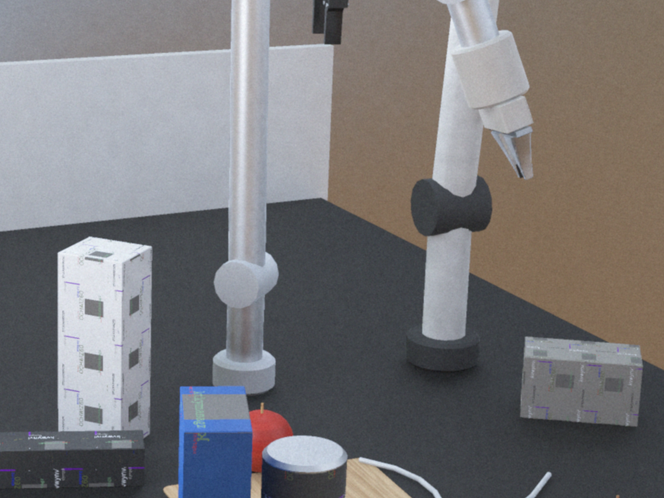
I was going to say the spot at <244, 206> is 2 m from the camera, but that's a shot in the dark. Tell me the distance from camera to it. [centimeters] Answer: Around 192 cm
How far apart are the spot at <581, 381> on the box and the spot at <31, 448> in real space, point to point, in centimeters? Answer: Around 60 cm
